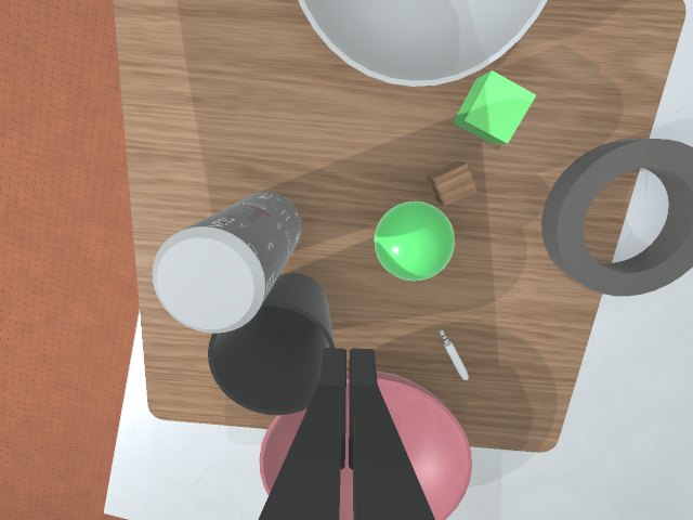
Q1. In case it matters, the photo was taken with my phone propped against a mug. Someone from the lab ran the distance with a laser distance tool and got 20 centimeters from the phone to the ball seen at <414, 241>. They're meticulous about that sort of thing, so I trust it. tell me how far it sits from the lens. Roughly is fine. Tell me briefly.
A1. The camera is separated from the ball seen at <414, 241> by 20 centimeters.

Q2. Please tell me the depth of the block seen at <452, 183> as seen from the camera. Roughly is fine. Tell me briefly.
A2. The z-distance from the camera to the block seen at <452, 183> is 21 centimeters.

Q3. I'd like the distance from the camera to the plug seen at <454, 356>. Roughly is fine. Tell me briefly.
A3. The range from the camera to the plug seen at <454, 356> is 26 centimeters.

